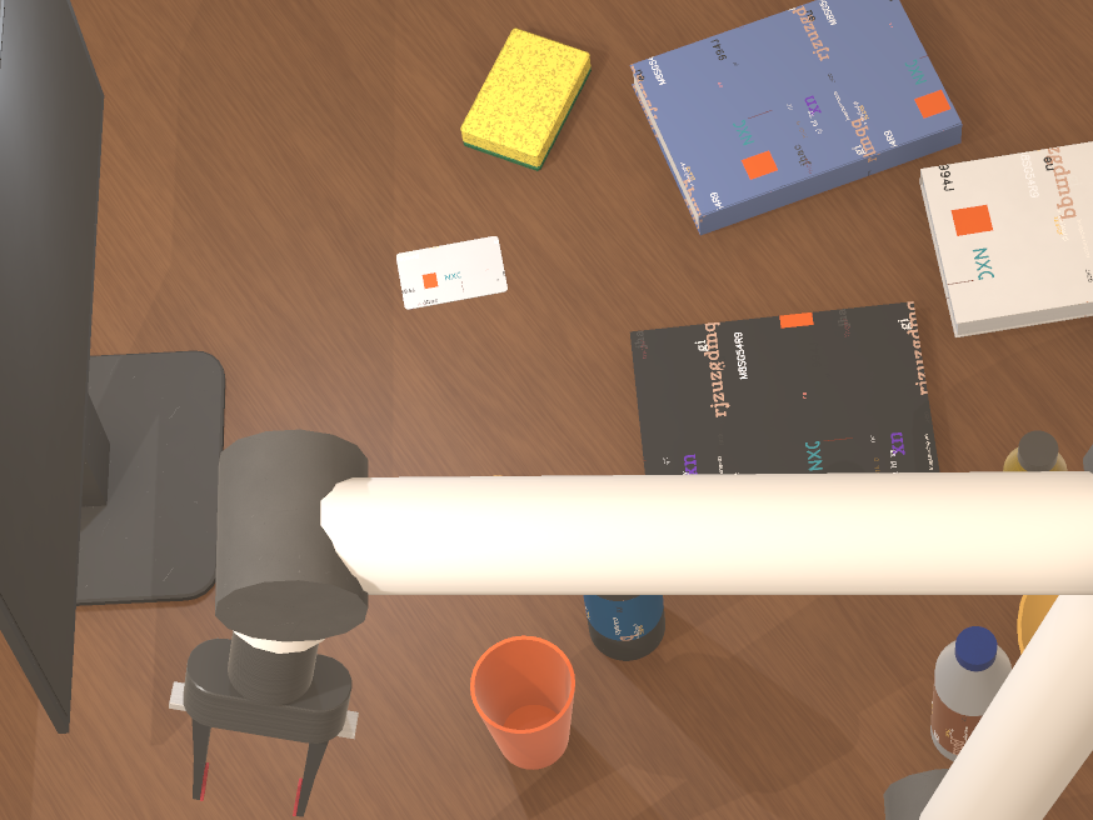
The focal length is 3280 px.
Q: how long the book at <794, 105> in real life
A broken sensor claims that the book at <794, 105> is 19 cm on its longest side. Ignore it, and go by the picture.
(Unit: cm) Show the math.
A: Depth ≈ 273.6 cm
Opposite edges: (663, 151), (927, 57)
Apparent size = sqrt((927 - 663)^2 + (151 - 57)^2) = 280 px
Real size = depth * apparent size / focal length = 273.6 * 280 / 3280 = 23.4 cm
